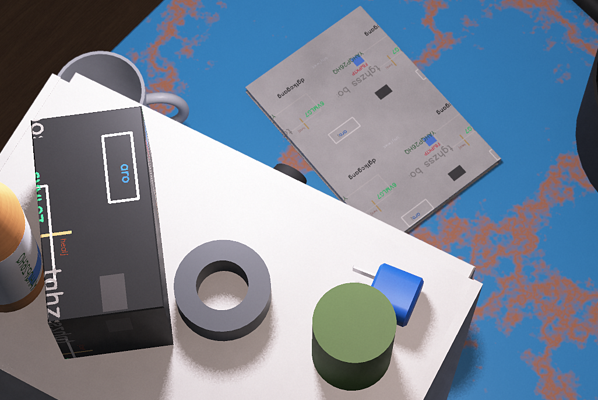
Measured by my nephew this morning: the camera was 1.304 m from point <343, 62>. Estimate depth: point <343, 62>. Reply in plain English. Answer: Point <343, 62> is at a depth of 1.304 m.
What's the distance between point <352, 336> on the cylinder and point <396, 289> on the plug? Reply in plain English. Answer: Going straight from point <352, 336> on the cylinder to point <396, 289> on the plug covers 0.054 m.
